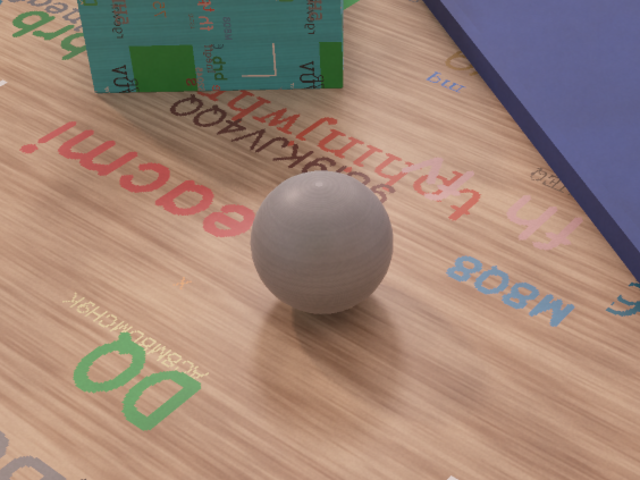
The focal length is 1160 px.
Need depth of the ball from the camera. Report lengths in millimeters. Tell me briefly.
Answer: Approximately 326 millimeters.
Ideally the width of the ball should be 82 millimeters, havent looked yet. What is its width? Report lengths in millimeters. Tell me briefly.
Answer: Around 41 millimeters across.
